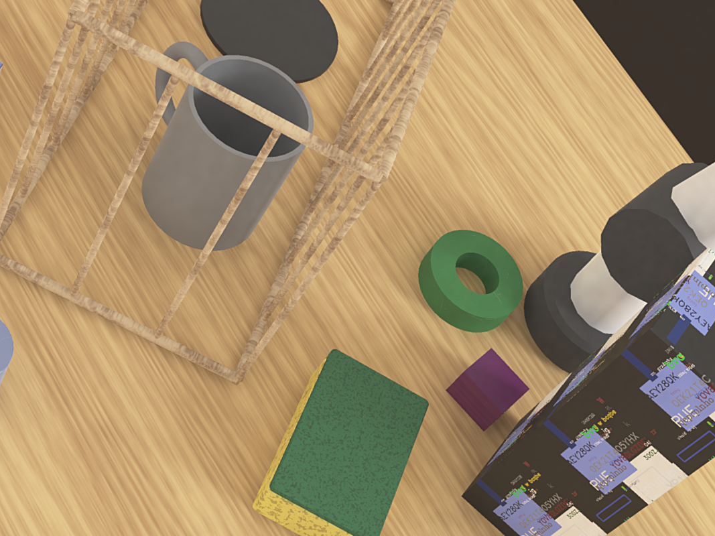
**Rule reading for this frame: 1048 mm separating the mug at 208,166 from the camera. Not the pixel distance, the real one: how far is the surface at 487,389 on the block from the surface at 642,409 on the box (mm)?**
206

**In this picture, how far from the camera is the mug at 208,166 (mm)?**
1048

